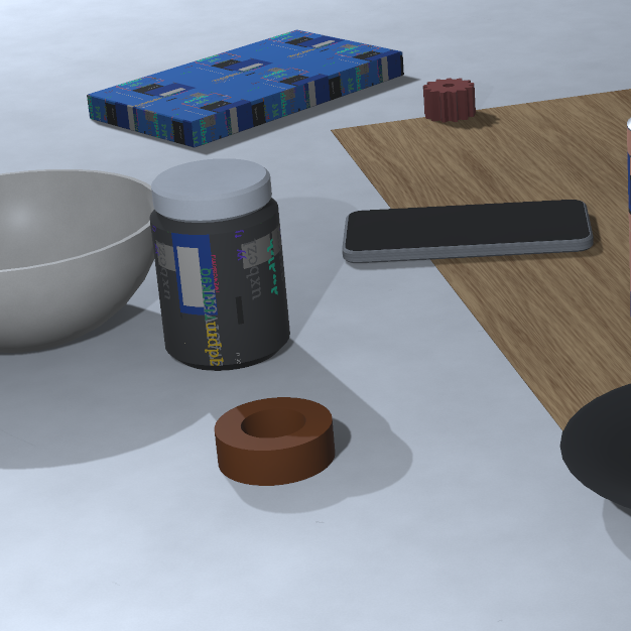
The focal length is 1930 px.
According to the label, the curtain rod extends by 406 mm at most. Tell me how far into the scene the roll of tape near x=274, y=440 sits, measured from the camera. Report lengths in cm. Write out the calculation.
Physical size ≈ 5.6 cm
Opposite edges: (217, 447), (333, 435)
Size in the image = √((333 - 217)² + (447 - 435)²) = 117 px
Depth = focal length · physical size / size in the image = 1930 · 5.6 / 117 = 92.4 cm
